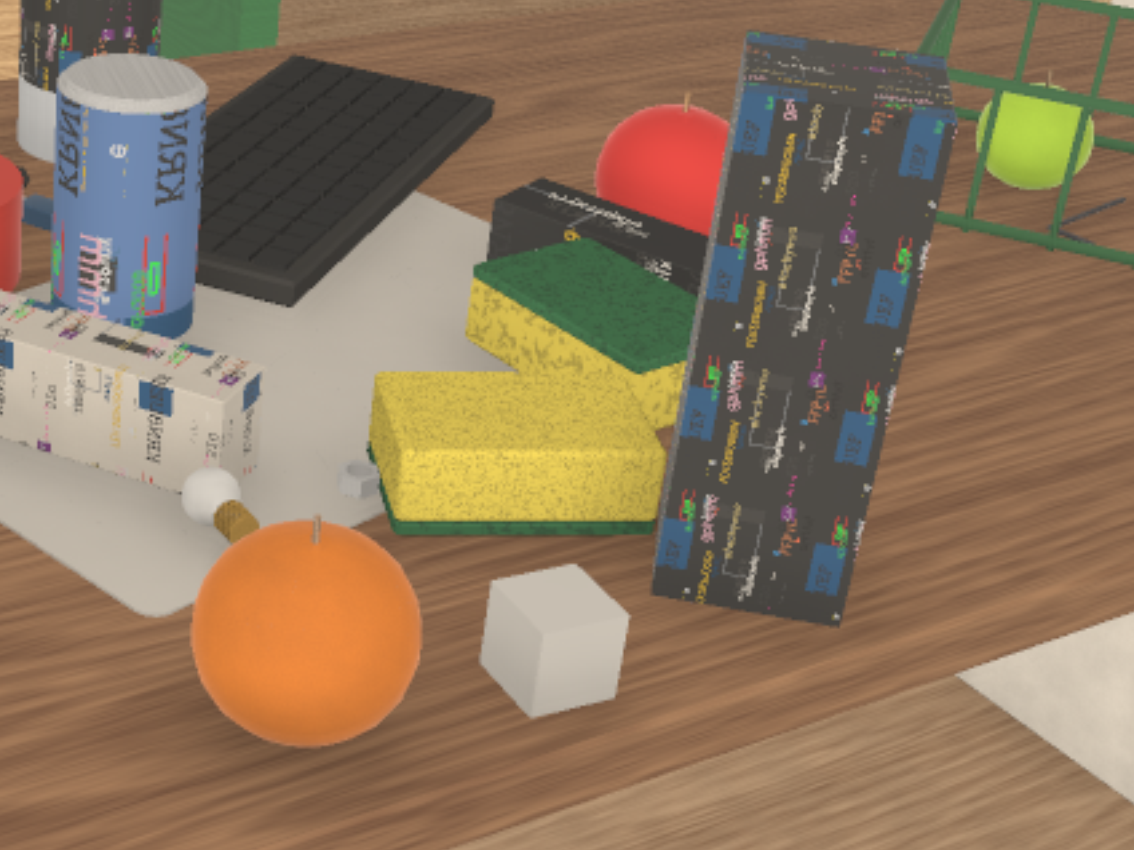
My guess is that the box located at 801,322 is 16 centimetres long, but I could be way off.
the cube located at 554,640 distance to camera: 76 centimetres.
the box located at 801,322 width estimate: 8 centimetres.
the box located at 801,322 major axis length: 22 centimetres.
